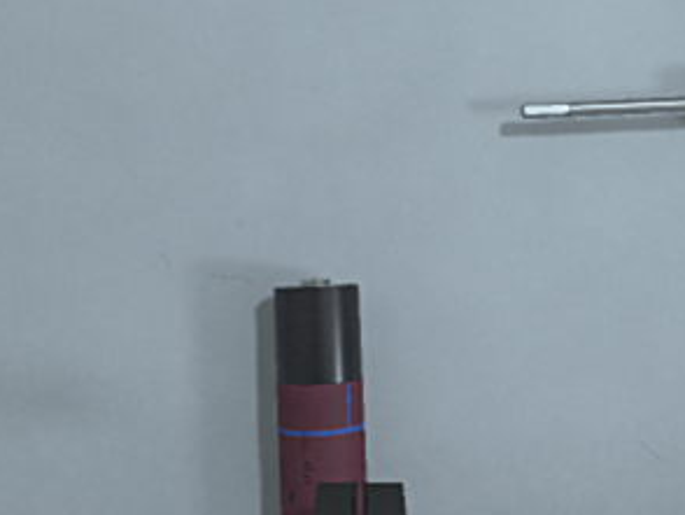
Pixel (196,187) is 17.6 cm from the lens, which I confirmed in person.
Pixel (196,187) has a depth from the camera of 17.6 cm.
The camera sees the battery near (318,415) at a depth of 15.7 cm.
